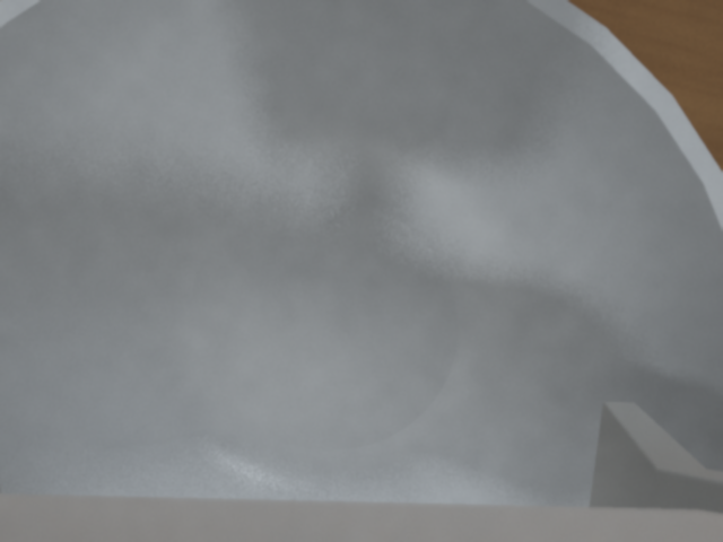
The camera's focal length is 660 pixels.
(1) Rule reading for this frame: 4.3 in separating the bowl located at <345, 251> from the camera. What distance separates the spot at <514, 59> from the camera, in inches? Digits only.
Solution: 3.1
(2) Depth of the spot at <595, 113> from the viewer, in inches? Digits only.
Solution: 3.1
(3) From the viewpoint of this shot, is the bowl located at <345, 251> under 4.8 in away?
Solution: yep
